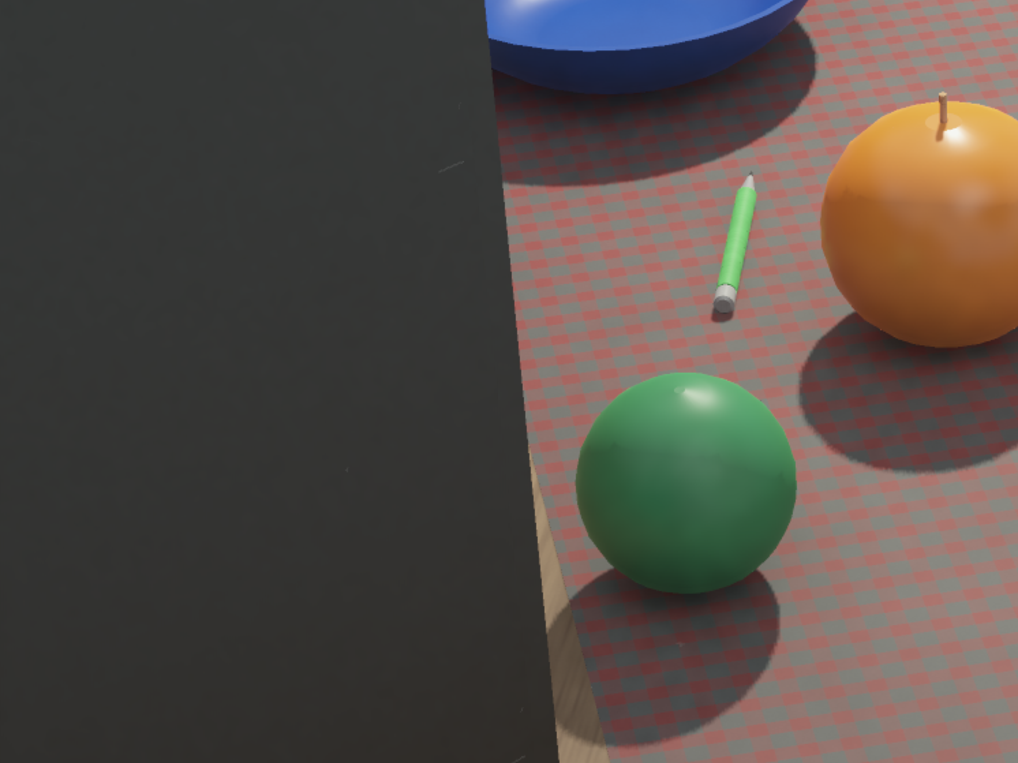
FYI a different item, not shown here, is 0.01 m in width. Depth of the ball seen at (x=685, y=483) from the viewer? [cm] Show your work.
Real size ≈ 6.5 cm
Endpoints: (576, 483), (796, 483)
Apparent size = 796 - 576 = 220 px
Focal length ≈ 4200 px
Distance from the camera = focal length · real size / apparent size = 4200 · 6.5 / 220 = 124.1 cm
